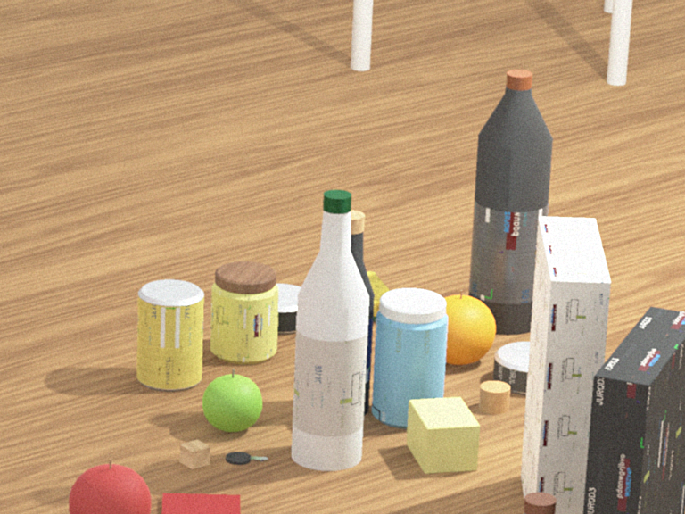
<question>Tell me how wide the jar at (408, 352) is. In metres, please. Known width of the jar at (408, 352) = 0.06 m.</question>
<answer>0.06 m.</answer>
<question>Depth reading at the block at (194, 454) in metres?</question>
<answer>Approx. 2.69 m.</answer>
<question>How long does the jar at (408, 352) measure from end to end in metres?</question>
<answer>Approx. 0.12 m.</answer>
